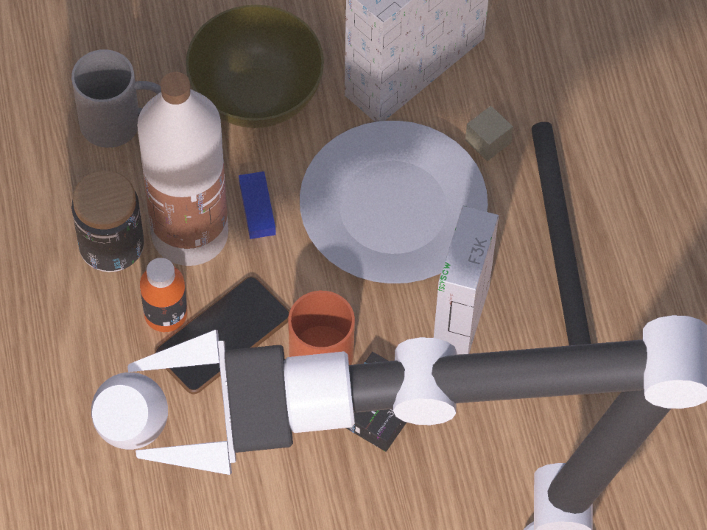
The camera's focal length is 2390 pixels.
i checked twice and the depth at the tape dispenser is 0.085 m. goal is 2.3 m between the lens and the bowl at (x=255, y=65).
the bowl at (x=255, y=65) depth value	2.8 m
